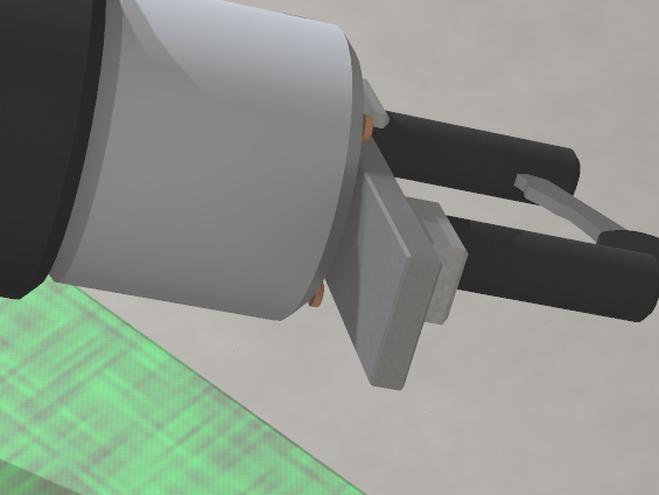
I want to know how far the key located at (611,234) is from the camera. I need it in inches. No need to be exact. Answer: 17in
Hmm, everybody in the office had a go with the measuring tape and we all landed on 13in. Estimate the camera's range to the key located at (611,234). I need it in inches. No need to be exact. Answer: 13in
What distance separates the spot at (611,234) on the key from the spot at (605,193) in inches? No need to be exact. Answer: 45in
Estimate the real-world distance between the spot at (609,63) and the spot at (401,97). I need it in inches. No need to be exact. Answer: 6in
